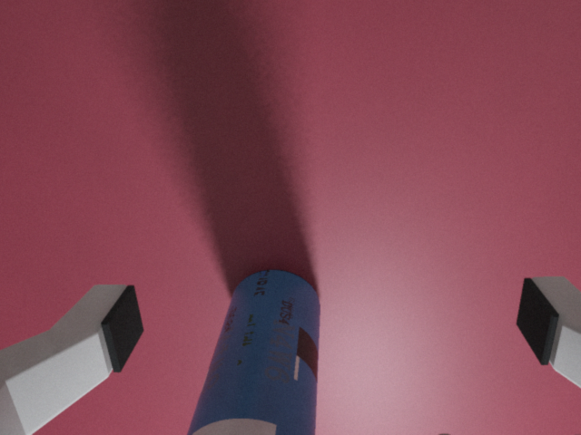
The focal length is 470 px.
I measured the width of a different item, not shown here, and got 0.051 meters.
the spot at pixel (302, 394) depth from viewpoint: 0.198 meters
